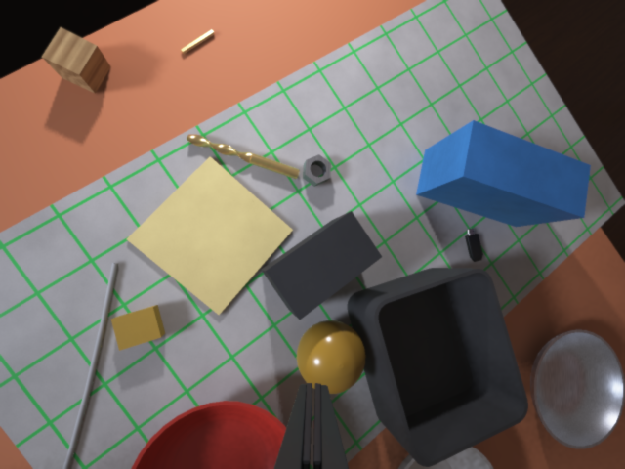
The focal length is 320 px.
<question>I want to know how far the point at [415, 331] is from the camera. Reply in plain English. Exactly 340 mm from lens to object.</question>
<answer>The distance from the camera to the point at [415, 331] is 340 mm.</answer>
